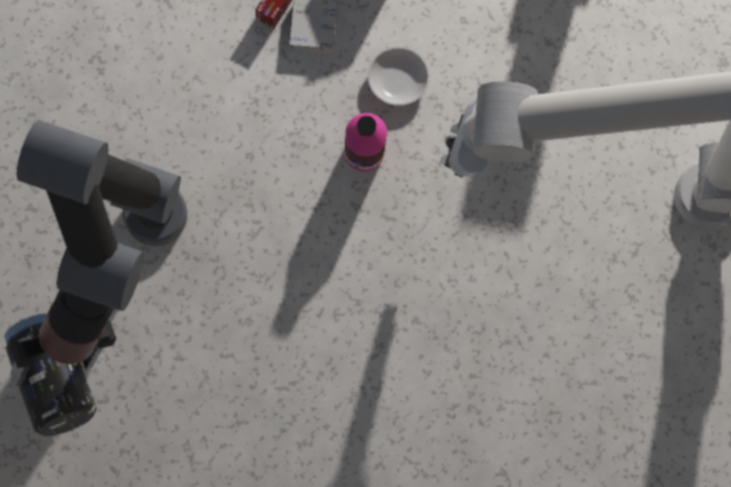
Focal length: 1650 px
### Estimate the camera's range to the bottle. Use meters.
2.49 meters

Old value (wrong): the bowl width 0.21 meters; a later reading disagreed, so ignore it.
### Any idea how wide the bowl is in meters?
0.09 meters

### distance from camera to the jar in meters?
2.17 meters

